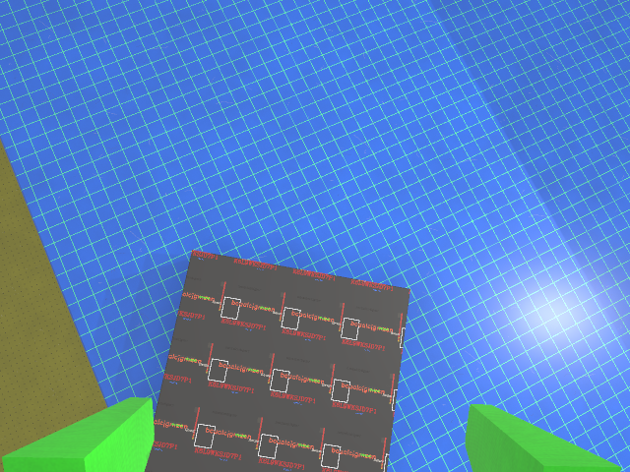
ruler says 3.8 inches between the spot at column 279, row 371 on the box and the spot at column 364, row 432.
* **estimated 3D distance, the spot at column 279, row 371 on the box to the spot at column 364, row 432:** 3.8 inches
